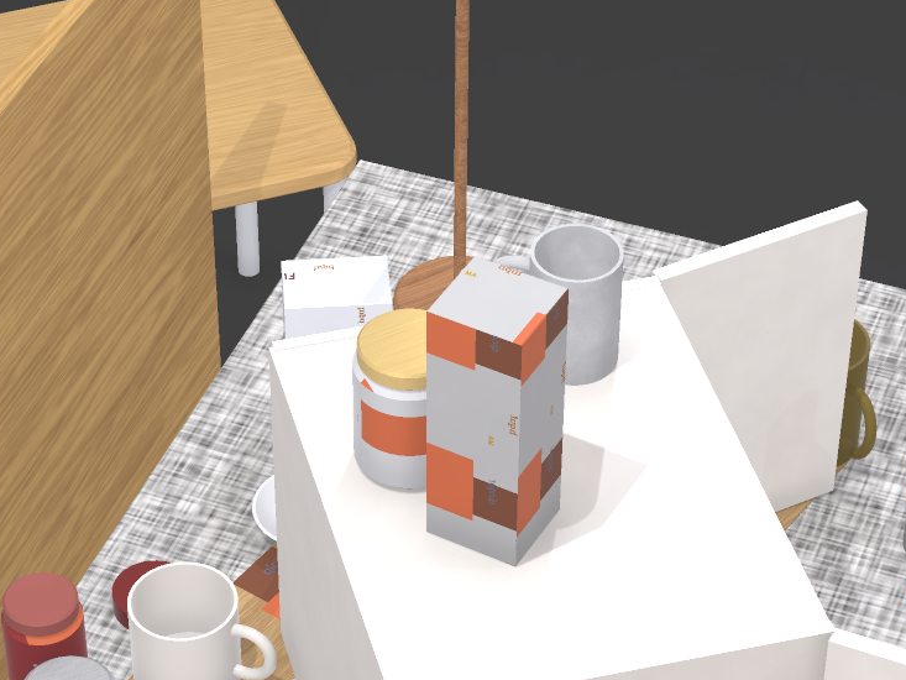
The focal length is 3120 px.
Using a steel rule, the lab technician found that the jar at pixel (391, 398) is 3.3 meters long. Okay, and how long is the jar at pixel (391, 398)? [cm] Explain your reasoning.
3.3 meters can't be right, so I'll go by the picture.
Distance from the camera ≈ 224.0 cm
Edges: (389, 312), (389, 485)
Span in the image = 485 - 312 = 173 px
Real span = distance from the camera · span in the image / focal length = 224.0 · 173 / 3120 = 12.4 cm
